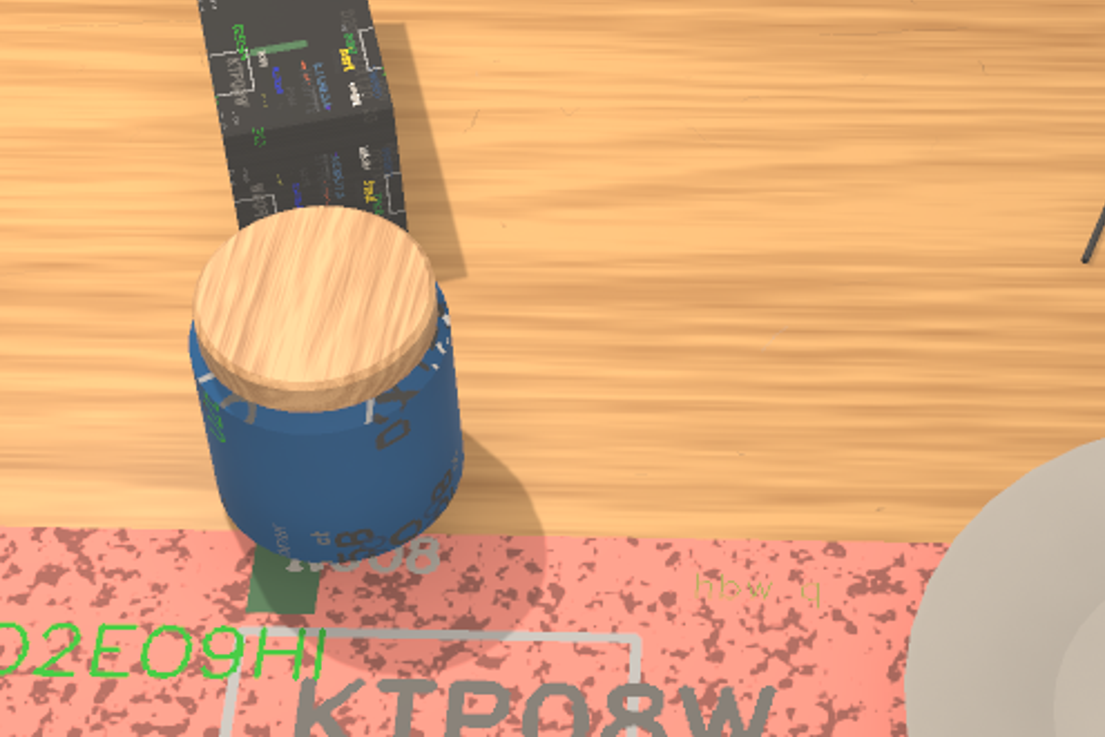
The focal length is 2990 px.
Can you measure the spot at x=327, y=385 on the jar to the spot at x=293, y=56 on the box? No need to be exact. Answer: about 17 centimeters
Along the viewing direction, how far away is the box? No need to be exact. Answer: about 107 centimeters
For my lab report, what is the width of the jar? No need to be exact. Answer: about 8 centimeters
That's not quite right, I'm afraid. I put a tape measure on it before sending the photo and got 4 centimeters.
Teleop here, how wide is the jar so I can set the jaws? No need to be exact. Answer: 4 centimeters
